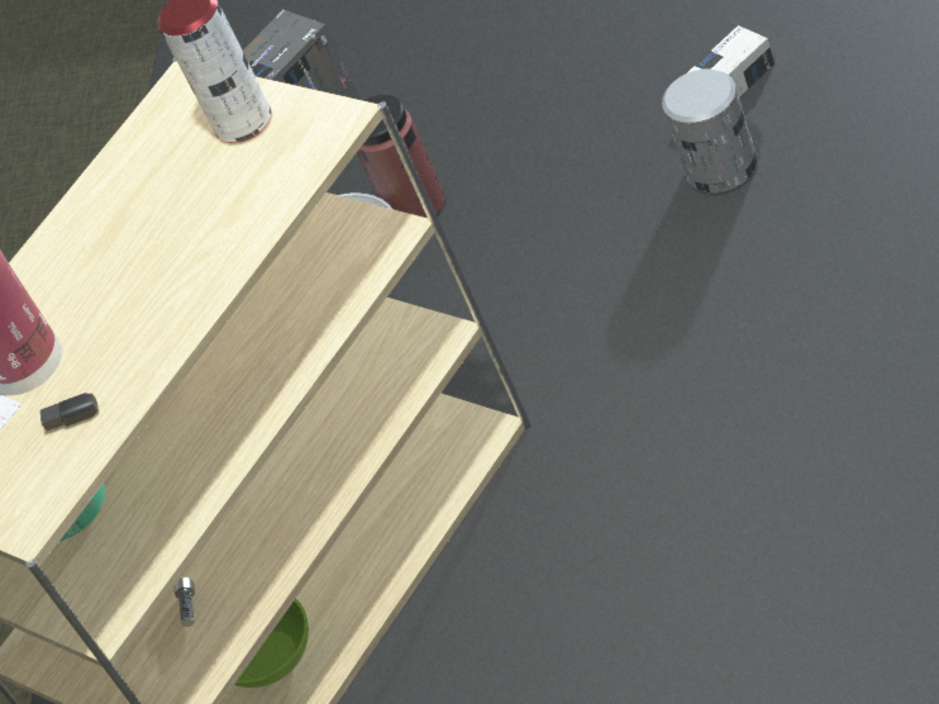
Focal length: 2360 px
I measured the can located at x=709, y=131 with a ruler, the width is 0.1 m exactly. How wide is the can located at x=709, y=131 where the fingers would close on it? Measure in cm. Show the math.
Real span ≈ 10.0 cm (as stated)
No estimate is needed, so the answer is 10.0 cm.
